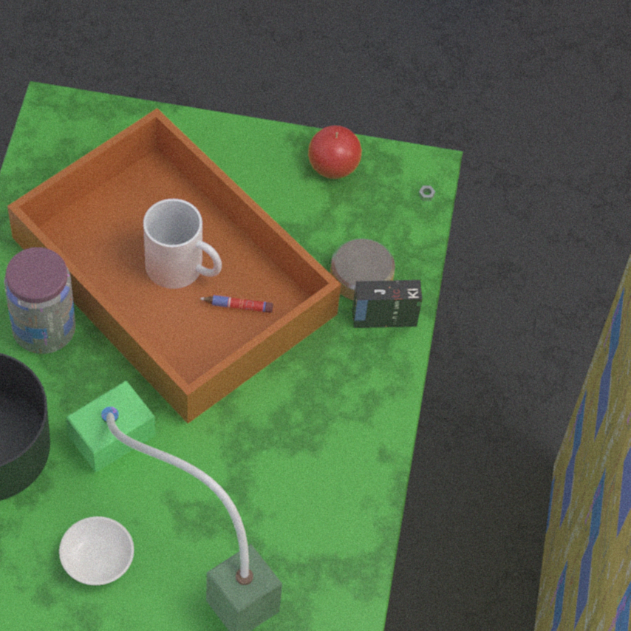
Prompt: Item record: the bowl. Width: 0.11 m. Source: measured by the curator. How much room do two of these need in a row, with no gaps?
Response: 0.22 m.

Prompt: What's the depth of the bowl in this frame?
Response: 2.83 m.

